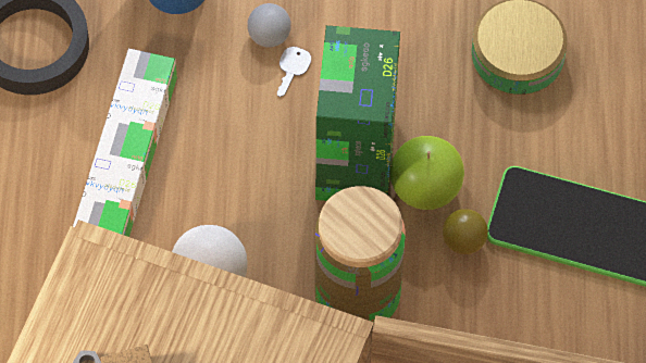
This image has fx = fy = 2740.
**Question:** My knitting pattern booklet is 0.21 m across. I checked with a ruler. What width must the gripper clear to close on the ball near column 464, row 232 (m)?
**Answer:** 0.04

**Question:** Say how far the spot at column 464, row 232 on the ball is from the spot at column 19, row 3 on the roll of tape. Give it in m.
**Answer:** 0.47

